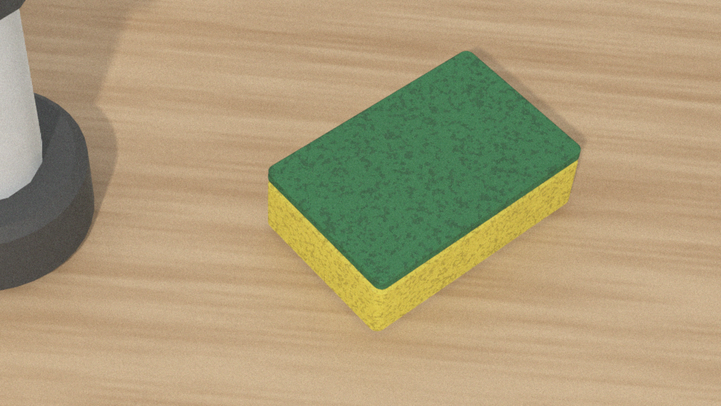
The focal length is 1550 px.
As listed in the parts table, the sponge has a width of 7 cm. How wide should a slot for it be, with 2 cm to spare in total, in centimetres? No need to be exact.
9 cm
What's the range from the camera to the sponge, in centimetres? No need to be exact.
55 cm
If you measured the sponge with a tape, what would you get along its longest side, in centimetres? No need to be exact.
10 cm
